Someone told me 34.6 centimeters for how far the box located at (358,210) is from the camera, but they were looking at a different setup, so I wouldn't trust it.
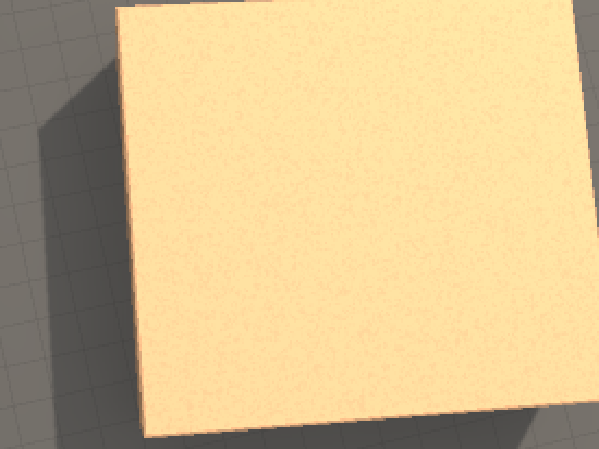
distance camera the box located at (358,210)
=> 31.1 centimeters
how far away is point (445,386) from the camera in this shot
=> 30.8 centimeters
